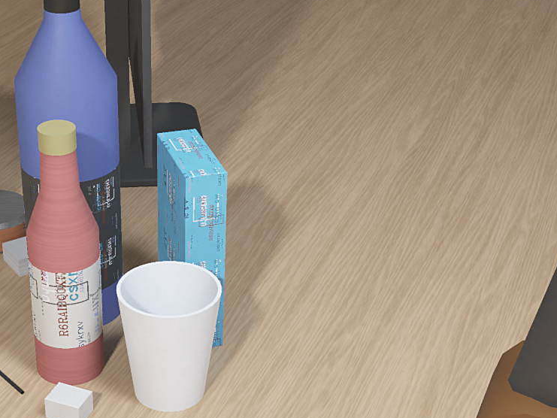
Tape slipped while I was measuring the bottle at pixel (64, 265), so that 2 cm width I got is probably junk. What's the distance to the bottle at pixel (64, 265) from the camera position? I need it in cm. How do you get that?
Physical span ~ 5.8 cm
Endpoints: (28, 254), (99, 251)
Span in pixels = sqrt((99 - 28)**2 + (254 - 251)**2) = 71 px
Focal length ~ 1130 px
Distance from the camera = focal length * physical span / span in pixels = 1130 * 5.8 / 71 = 92.3 cm
